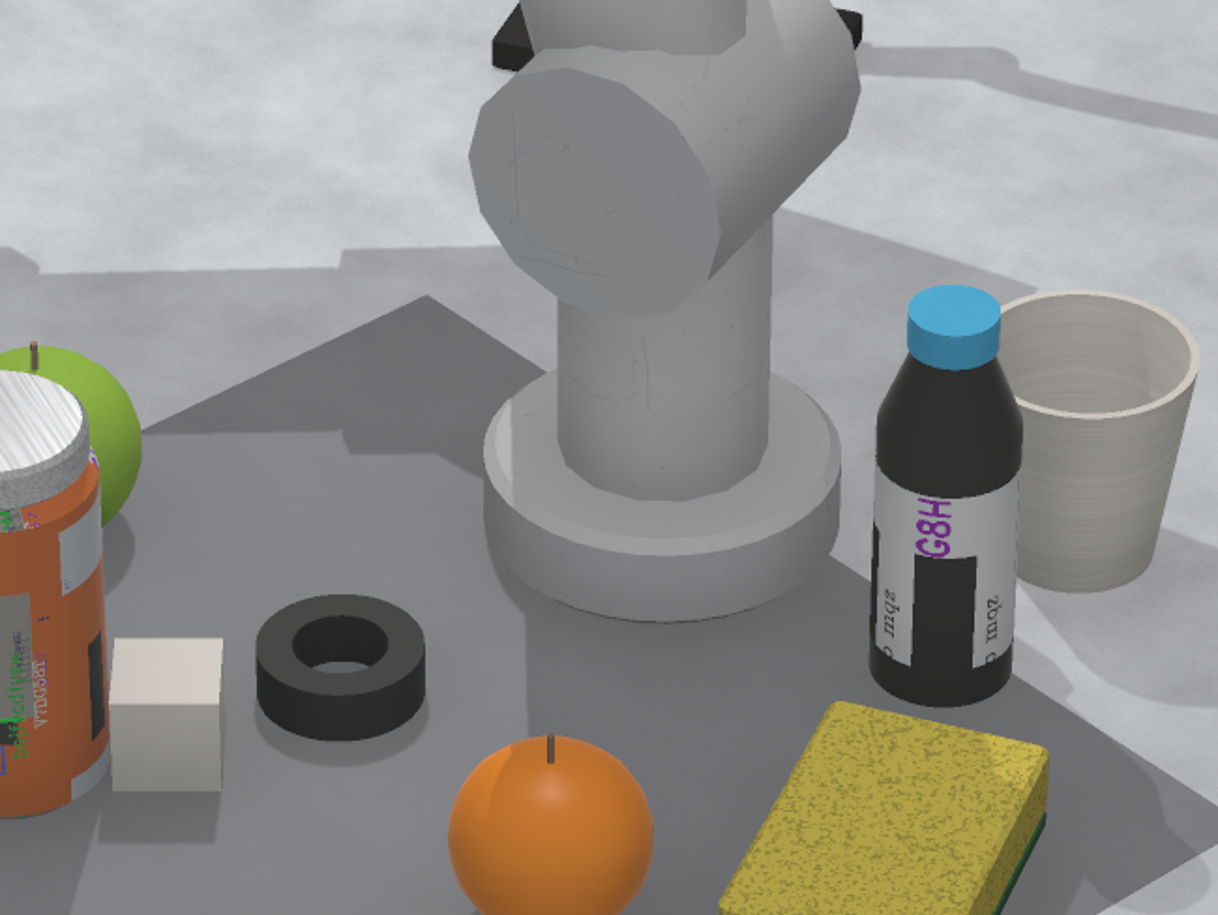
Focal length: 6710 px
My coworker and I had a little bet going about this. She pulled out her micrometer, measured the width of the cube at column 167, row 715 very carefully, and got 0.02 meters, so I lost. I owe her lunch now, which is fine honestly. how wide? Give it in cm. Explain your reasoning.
Physical size ≈ 2.0 cm (from the question)
There's nothing to calculate: the width is 2.0 cm.
